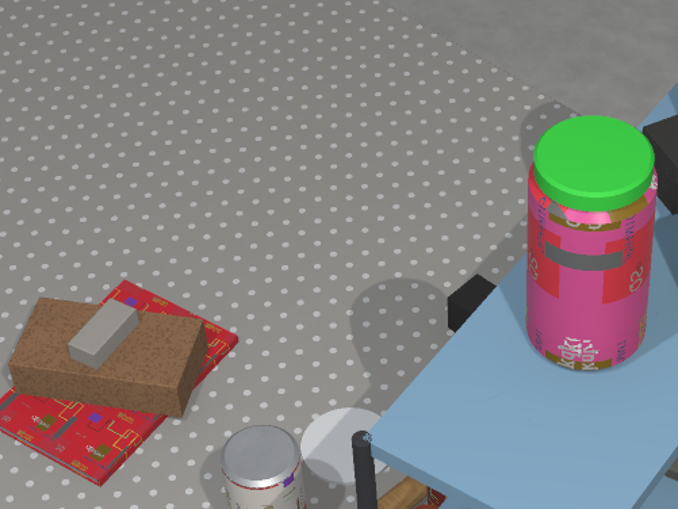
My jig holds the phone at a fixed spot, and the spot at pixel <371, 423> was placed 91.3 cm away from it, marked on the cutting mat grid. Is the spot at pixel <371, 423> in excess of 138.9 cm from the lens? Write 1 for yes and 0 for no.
0

